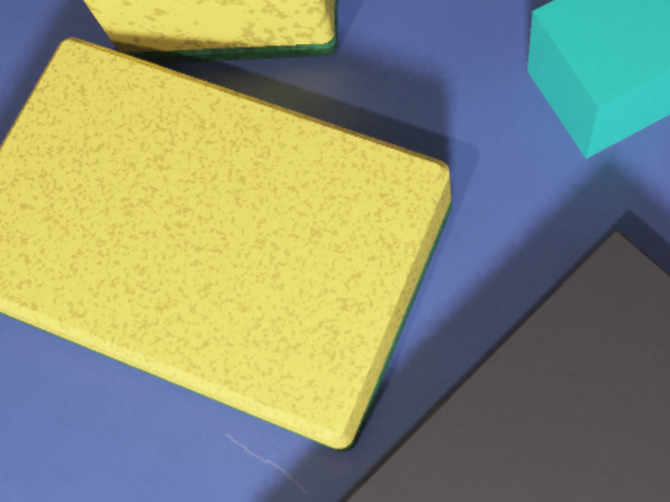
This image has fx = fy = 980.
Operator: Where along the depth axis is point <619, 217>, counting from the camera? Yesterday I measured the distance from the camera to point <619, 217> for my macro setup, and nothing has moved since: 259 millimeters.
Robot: That's 259 millimeters.
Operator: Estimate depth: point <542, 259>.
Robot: It's 258 millimeters away.
